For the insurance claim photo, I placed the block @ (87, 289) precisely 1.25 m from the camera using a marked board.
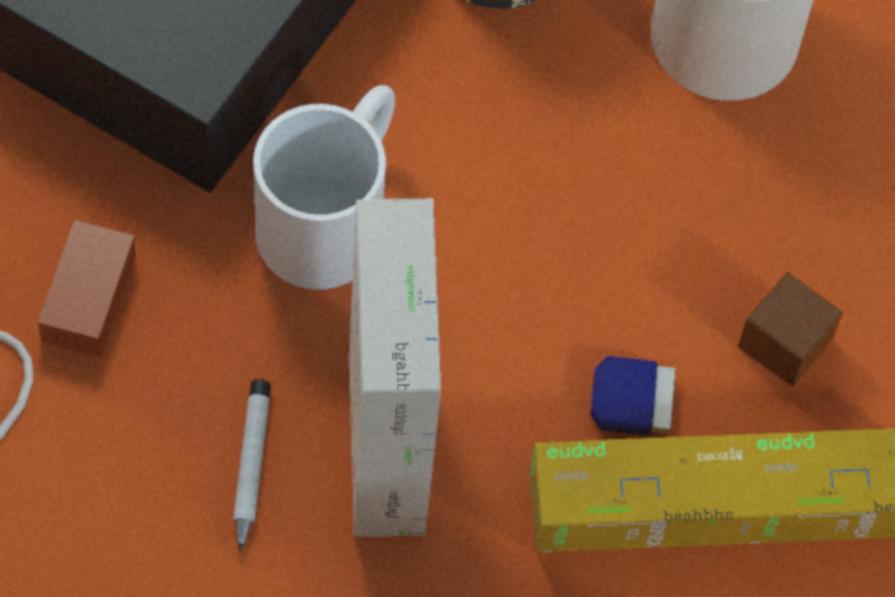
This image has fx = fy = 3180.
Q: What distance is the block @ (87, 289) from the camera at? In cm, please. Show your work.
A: Depth: about 125.0 cm (given)
There's nothing to calculate: the depth is 125.0 cm.
